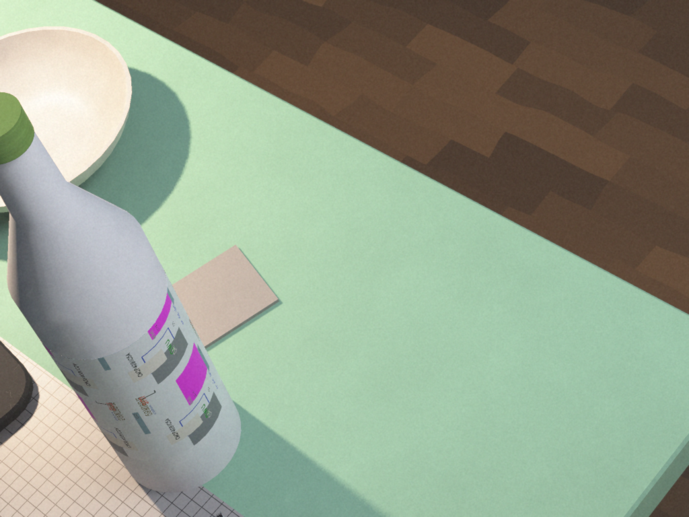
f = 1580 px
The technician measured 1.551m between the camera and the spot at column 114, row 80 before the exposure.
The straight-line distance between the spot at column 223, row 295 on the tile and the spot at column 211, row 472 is 0.179m.
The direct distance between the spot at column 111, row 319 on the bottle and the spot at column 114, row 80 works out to 0.496m.
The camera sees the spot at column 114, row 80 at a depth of 1.551m.
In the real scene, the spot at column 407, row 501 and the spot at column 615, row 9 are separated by 1.702m, point to point.
